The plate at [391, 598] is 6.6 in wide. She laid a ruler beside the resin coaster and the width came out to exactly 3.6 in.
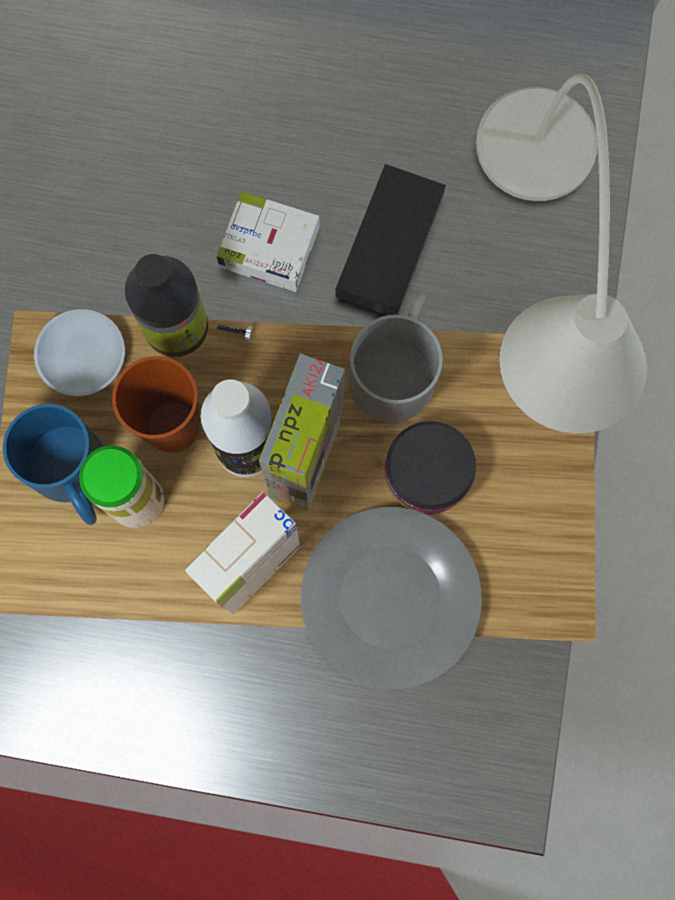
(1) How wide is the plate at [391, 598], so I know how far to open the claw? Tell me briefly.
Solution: 6.6 in
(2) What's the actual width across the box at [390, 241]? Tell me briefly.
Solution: 2.6 in
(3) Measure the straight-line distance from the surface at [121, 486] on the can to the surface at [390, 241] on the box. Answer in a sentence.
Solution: I get 14.6 in.
